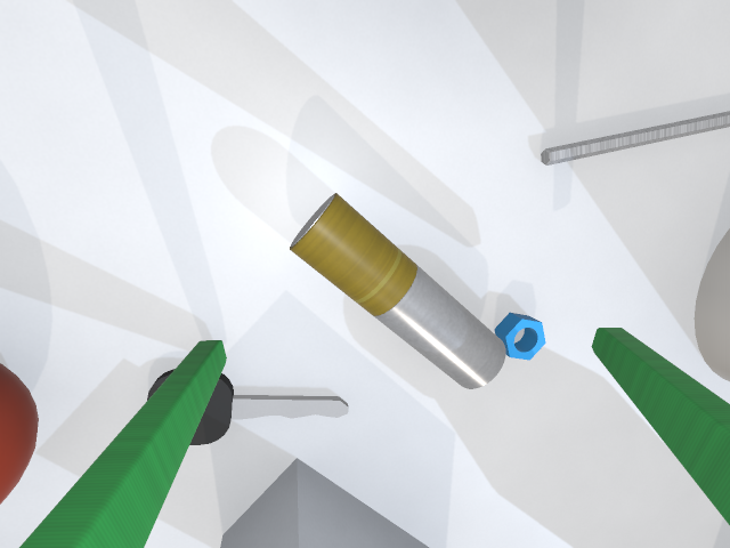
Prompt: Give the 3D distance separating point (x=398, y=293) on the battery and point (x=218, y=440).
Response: Approximately 7.1 cm.

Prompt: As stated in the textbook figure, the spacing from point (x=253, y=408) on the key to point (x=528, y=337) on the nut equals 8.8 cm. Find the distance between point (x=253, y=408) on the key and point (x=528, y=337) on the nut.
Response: 8.8 cm.

